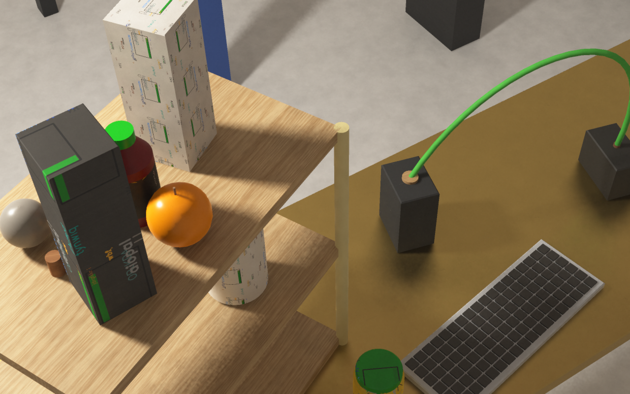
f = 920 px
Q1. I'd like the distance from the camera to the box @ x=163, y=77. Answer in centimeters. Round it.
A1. ~96 centimetres.

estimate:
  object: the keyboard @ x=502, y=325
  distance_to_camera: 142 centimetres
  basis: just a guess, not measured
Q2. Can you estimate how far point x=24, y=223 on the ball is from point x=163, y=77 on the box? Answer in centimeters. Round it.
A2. ~21 centimetres.

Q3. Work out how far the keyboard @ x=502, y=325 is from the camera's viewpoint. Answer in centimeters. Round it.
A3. ~145 centimetres.

